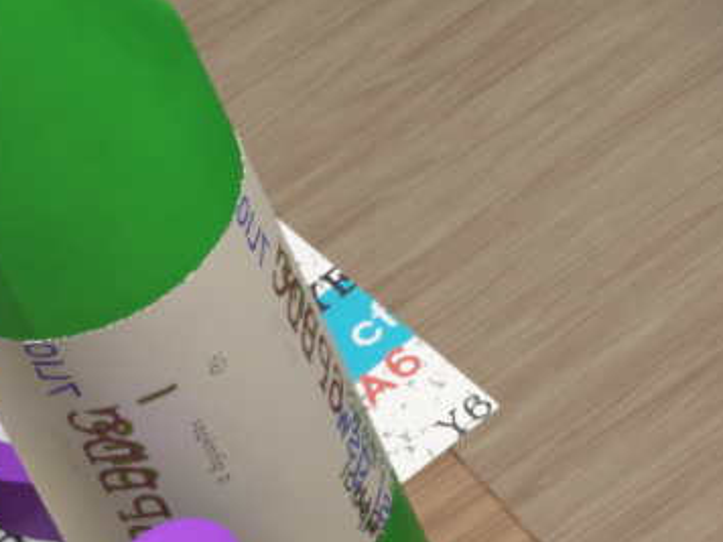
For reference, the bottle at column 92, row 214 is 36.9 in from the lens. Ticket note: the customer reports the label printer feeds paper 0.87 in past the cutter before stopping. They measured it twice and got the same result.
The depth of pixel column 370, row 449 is 40.4 in.
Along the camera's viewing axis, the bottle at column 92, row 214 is 36.9 in out.
